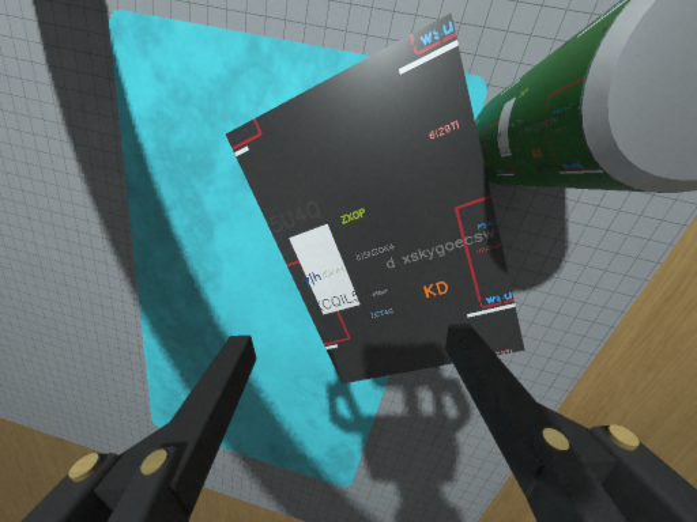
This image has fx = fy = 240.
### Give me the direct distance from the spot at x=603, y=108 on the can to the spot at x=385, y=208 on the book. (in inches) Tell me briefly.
Approximately 5 inches.

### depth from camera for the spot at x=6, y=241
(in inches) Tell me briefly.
Depth: 11 inches.

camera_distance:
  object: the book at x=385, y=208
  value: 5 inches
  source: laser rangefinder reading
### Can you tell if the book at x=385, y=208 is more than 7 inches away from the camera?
No

